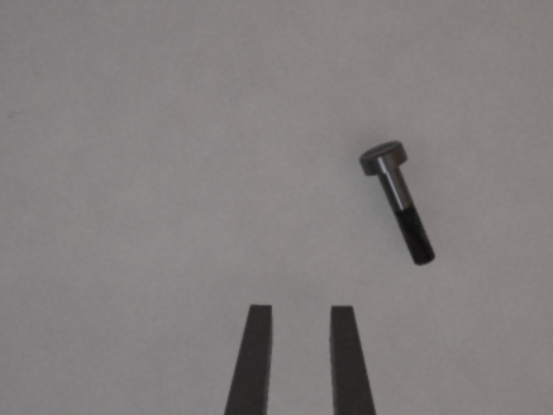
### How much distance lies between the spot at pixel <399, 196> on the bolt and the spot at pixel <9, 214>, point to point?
104 millimeters

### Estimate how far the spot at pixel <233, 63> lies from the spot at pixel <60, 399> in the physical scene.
112 millimeters

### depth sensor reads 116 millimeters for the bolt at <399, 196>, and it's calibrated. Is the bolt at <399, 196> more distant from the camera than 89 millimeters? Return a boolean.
true

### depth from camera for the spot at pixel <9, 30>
120 millimeters

